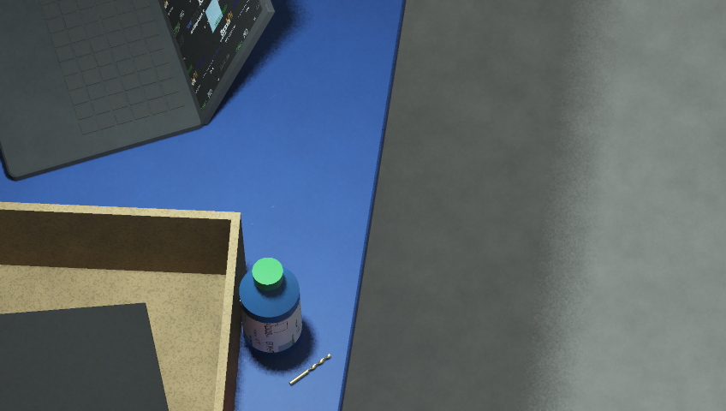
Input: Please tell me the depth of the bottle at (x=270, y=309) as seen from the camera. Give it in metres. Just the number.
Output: 2.91
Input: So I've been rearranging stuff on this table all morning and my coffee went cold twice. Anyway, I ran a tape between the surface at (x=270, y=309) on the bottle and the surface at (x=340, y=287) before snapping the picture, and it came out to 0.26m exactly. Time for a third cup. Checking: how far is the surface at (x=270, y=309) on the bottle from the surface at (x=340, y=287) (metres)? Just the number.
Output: 0.26
